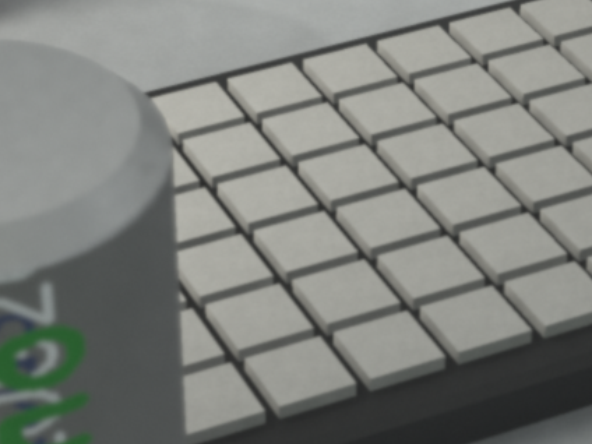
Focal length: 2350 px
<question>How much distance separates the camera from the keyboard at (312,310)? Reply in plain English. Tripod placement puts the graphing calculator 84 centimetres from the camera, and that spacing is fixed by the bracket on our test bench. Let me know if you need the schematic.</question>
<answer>Depth: 46.7 centimetres.</answer>
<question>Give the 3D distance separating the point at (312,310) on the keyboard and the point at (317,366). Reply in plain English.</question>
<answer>About 2 centimetres.</answer>
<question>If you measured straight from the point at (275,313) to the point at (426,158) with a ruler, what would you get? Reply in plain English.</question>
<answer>I'd say 6.3 centimetres.</answer>
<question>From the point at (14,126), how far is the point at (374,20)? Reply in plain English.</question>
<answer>approx 29.4 centimetres</answer>
